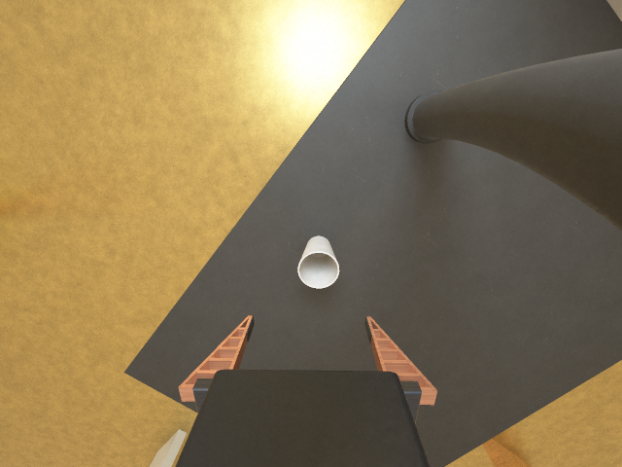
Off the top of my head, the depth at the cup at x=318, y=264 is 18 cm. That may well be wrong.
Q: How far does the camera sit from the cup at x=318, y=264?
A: 56.4 cm
